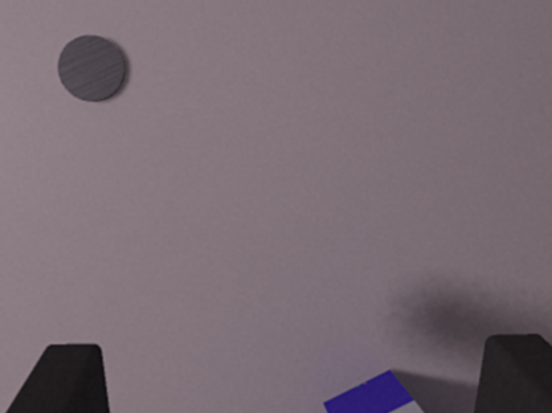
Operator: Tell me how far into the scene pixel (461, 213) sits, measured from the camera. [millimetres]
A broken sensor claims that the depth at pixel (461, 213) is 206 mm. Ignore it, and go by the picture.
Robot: 190 mm
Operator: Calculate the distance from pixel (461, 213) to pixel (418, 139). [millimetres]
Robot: 35 mm
